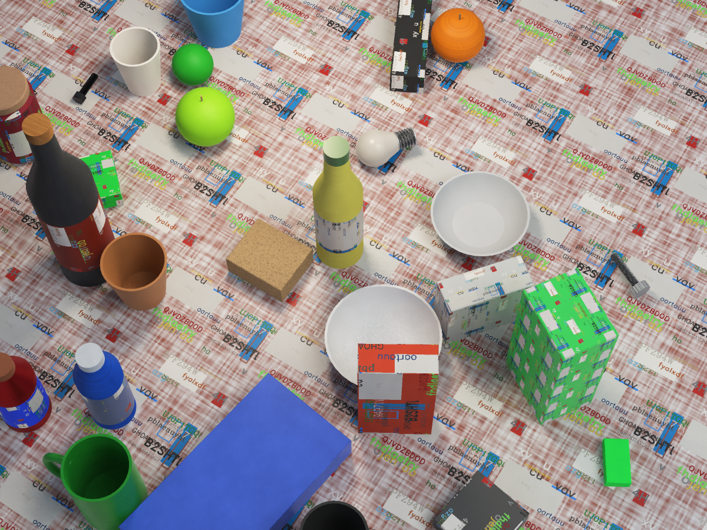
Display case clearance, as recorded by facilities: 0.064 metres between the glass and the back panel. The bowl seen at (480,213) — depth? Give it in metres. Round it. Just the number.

1.6

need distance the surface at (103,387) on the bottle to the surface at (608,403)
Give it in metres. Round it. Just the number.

0.6

